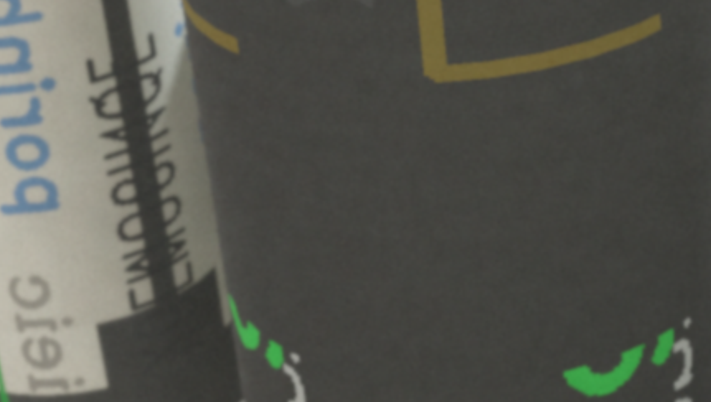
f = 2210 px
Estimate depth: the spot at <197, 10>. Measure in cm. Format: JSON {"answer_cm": 25.1}
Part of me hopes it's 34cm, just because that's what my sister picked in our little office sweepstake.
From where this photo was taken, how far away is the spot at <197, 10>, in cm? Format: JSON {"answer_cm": 25.1}
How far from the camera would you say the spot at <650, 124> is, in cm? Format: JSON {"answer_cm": 24.4}
